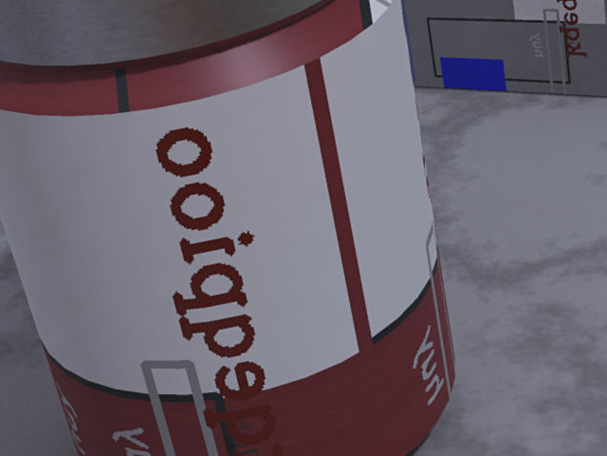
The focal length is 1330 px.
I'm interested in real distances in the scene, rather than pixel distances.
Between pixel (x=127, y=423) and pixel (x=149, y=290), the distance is 31 mm.
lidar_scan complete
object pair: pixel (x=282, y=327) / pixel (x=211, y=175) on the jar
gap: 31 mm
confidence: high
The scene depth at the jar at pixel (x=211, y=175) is 206 mm.
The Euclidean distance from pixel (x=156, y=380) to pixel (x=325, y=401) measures 29 mm.
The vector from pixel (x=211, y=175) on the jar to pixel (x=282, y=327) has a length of 31 mm.
